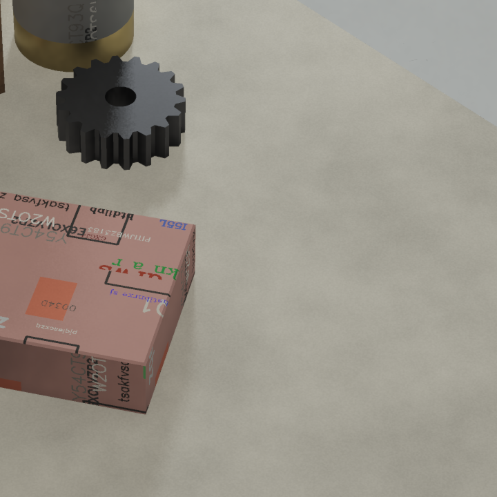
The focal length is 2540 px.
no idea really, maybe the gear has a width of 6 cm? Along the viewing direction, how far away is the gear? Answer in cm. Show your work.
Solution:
True span ≈ 5.0 cm
Edges: (56, 113), (185, 113)
Apparent span = 185 - 56 = 129 px
Depth = focal length * true span / apparent span = 2540 * 5.0 / 129 = 98.4 cm
